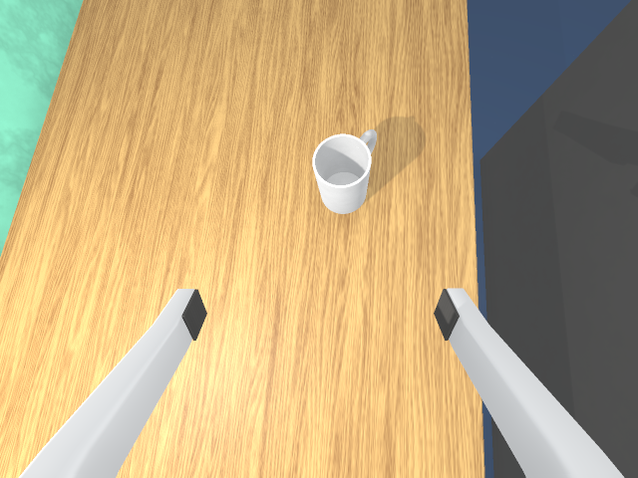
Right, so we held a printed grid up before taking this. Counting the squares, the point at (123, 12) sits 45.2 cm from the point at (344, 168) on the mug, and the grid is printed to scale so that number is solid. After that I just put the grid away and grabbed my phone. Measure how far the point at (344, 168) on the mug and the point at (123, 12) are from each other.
45.2 cm

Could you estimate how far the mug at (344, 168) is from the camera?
31.7 cm

